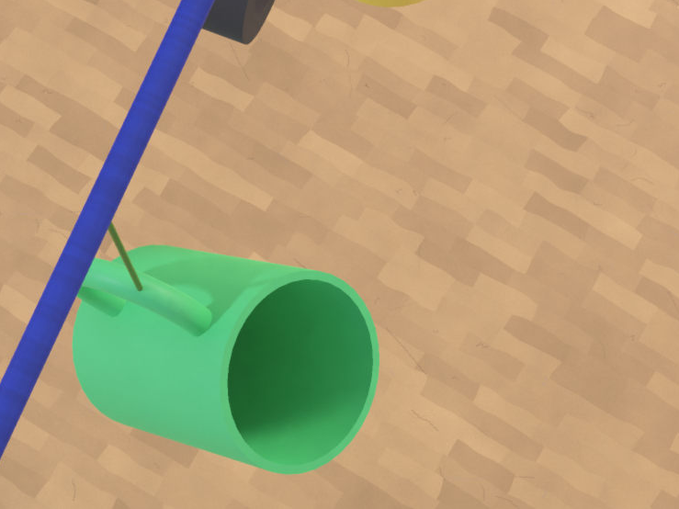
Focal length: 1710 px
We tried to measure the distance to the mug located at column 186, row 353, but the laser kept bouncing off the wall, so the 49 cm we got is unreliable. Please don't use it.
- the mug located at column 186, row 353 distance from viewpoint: 55.6 cm
